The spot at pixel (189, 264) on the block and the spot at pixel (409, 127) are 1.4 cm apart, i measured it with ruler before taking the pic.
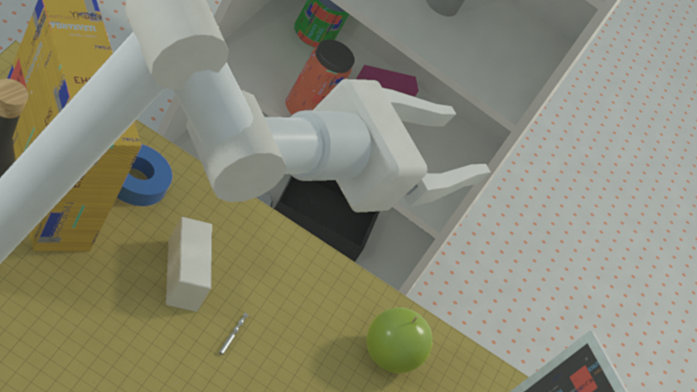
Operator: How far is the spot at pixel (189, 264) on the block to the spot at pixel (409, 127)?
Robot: About 1.38 m, going by the photo. Is 1.4 cm a typo?
